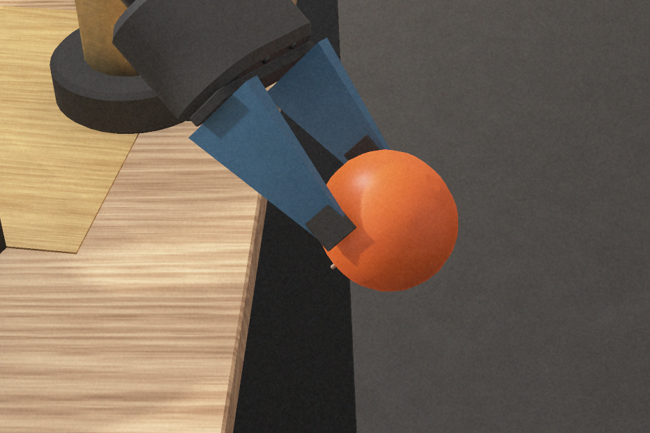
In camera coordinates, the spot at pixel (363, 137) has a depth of 83.3 cm.
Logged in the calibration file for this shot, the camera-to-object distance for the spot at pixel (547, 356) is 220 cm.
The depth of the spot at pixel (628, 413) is 210 cm.
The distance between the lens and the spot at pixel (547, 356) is 220 cm.
